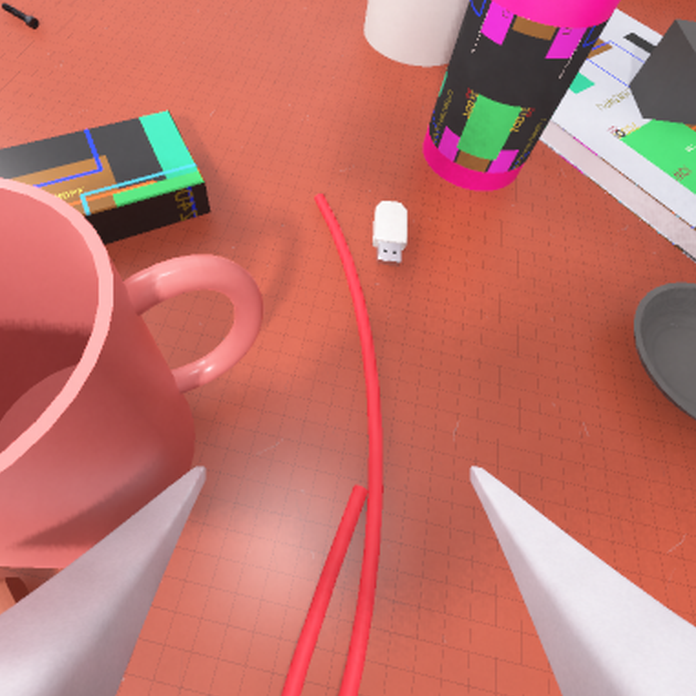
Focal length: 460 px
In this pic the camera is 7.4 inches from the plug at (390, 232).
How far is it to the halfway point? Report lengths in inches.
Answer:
3.7 inches
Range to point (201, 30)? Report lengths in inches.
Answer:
9.5 inches
